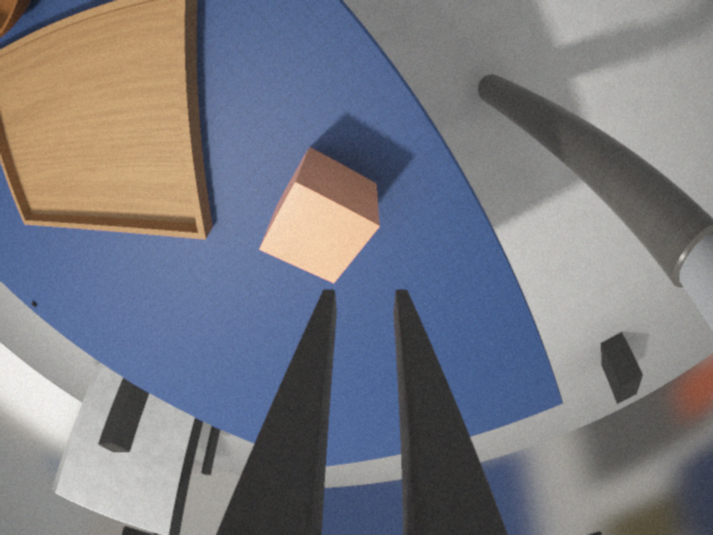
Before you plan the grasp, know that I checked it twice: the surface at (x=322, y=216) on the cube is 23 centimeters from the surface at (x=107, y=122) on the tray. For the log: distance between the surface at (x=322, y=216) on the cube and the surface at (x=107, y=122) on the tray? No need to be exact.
23 centimeters.
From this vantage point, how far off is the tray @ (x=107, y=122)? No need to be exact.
22 centimeters.
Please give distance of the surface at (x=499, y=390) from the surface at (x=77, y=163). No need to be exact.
72 centimeters.
